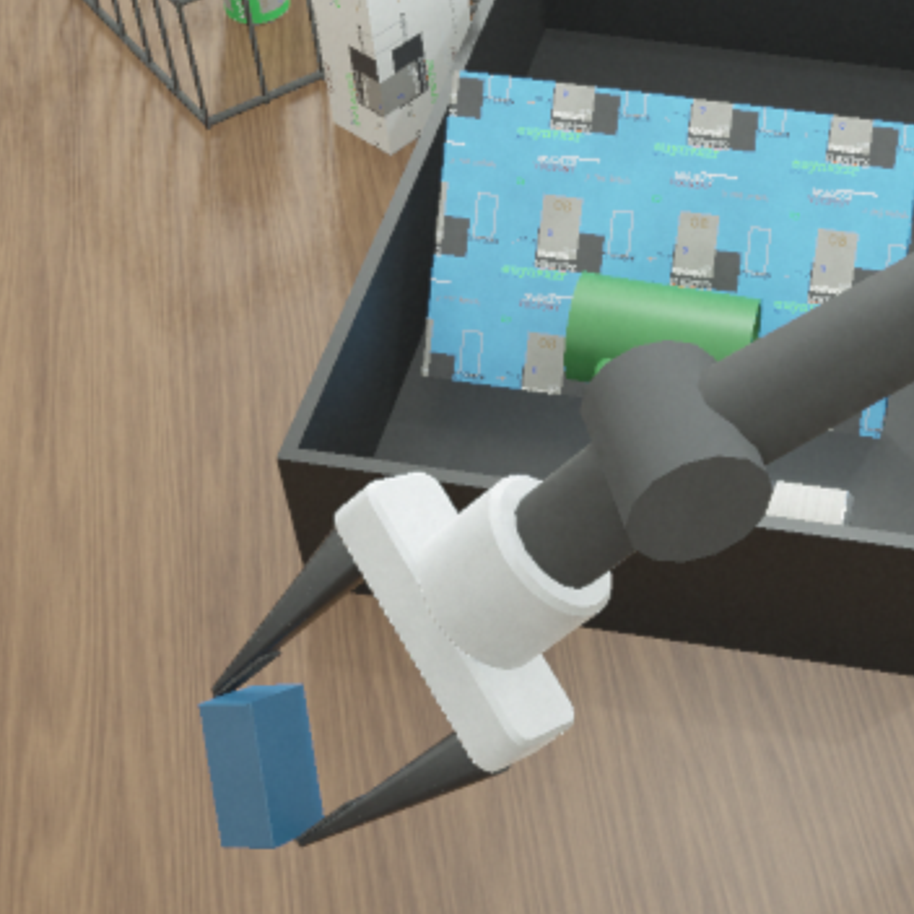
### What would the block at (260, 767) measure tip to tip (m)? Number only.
0.074

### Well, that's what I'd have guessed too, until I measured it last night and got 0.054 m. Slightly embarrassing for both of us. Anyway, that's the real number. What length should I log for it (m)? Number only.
0.054

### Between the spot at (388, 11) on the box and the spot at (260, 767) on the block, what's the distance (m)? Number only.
0.509

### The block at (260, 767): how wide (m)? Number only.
0.033

